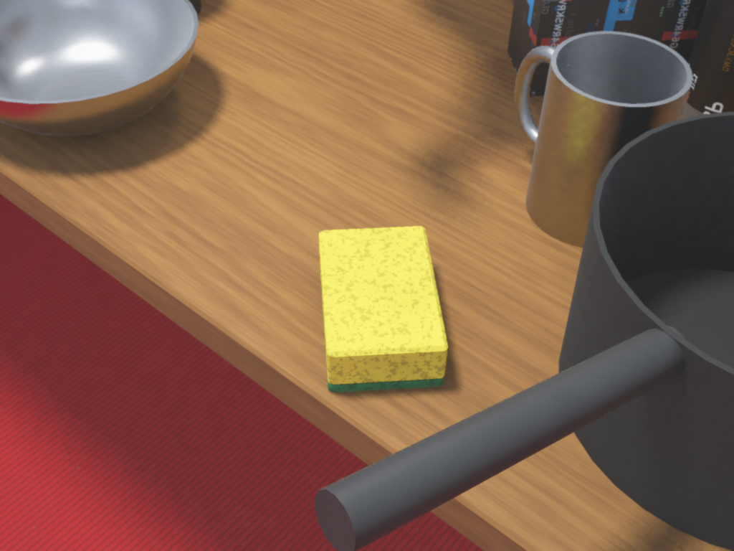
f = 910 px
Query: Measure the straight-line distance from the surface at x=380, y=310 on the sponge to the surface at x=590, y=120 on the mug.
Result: 161 mm
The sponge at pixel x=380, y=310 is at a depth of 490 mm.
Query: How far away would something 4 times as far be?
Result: 1960 mm
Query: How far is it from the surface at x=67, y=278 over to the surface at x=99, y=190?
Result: 883 mm
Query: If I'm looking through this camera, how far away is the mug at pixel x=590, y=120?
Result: 513 mm
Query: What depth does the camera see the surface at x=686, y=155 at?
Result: 494 mm
